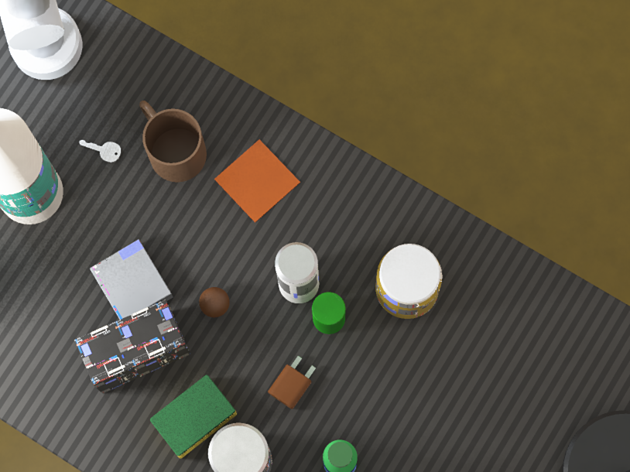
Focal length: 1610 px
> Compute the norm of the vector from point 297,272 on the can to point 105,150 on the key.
35 cm
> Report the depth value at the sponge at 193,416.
205 cm
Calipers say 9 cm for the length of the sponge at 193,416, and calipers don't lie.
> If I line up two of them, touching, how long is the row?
18 cm
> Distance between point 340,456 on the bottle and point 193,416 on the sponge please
21 cm
